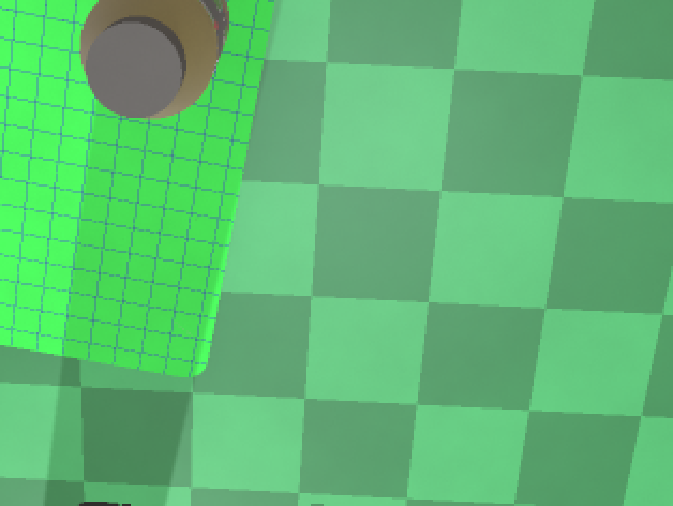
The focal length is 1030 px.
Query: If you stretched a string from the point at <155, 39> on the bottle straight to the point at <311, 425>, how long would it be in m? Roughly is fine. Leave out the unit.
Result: 0.23
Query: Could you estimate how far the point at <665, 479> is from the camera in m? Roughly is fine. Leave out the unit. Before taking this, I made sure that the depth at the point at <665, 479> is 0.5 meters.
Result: 0.5
